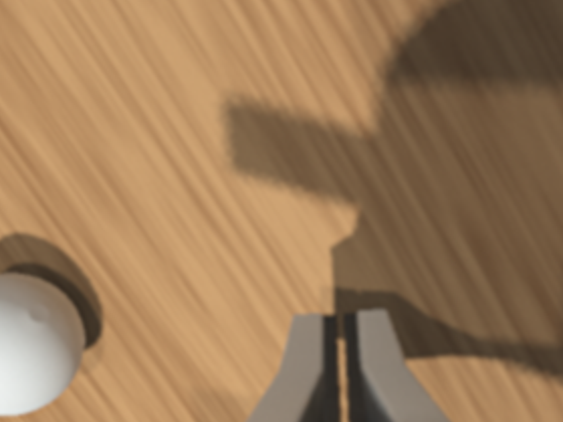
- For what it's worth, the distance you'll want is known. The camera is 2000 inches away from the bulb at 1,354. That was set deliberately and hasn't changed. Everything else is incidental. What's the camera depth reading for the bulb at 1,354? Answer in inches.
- It looks closer to 6.9 inches, so I'd double-check that 2000 inches.
